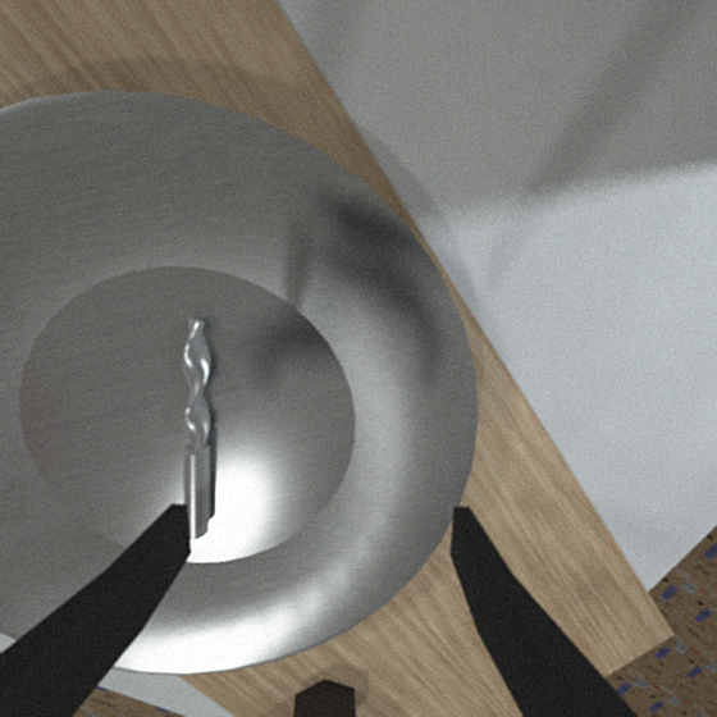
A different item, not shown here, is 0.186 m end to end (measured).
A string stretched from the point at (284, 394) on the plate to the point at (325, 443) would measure 0.033 m.
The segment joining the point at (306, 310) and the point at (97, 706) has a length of 2.202 m.
